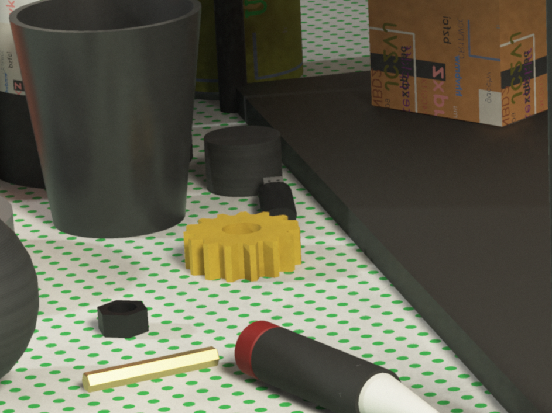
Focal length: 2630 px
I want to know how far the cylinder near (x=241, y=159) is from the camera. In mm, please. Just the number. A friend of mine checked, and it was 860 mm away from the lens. 860
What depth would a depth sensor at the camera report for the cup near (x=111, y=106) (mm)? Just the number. 808
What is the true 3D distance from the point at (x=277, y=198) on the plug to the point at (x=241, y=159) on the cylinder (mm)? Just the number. 33
